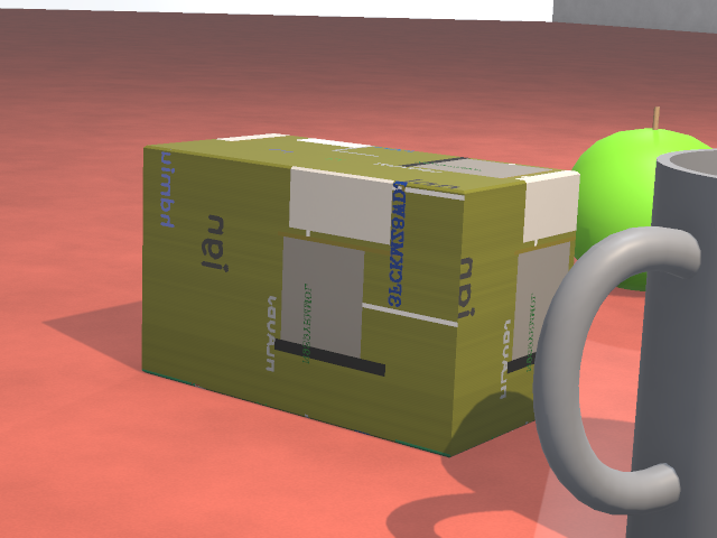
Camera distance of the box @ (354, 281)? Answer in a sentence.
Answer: That's 415 mm.
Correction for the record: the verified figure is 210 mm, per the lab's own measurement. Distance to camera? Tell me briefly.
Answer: Depth: 210 mm.
